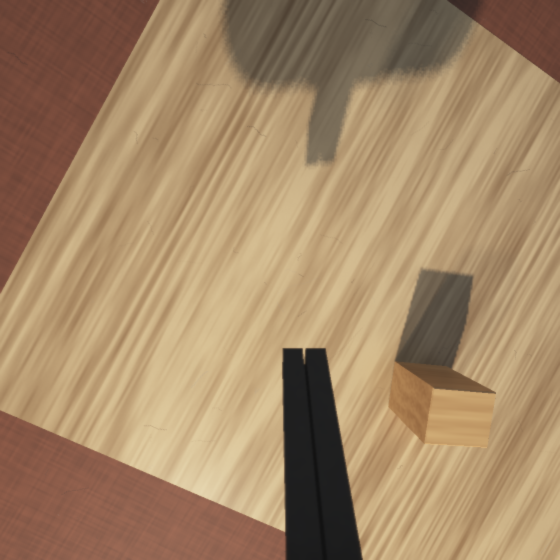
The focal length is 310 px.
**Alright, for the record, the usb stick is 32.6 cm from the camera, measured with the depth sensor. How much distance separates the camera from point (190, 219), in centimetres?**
18.1 cm.

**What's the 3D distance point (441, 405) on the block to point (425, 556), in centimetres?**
13.6 cm.

